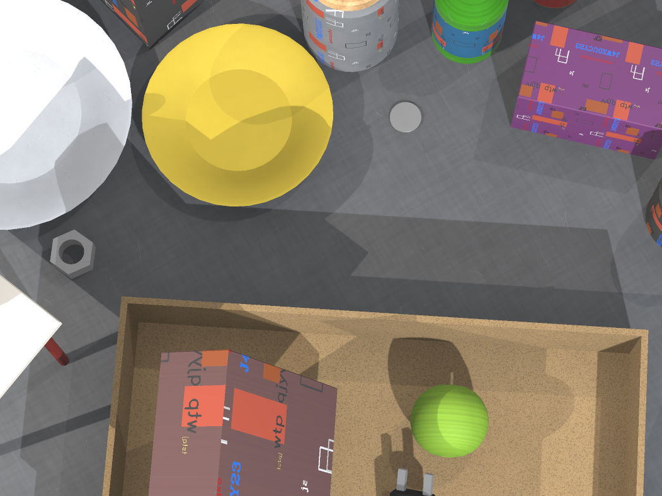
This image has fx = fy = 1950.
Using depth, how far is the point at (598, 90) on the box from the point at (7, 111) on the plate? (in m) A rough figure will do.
0.5
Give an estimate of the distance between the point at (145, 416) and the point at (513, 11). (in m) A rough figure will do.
0.4
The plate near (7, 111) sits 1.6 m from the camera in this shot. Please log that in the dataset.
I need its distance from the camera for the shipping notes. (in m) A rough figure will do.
1.6
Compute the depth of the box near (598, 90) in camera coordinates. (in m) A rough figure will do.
1.5
